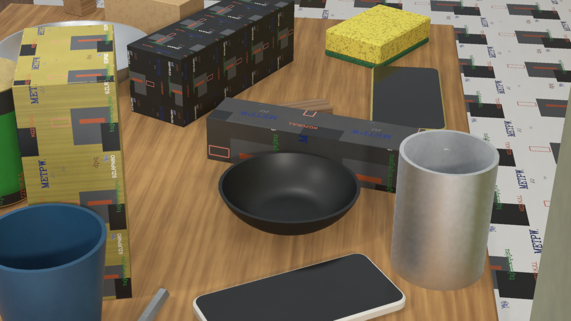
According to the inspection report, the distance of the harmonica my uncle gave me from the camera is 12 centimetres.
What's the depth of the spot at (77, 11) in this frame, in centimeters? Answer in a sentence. The depth is 118.2 centimetres.
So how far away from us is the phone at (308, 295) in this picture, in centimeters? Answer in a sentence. That's 66.8 centimetres.
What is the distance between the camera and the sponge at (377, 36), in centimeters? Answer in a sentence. It's roughly 105.2 centimetres from the lens.
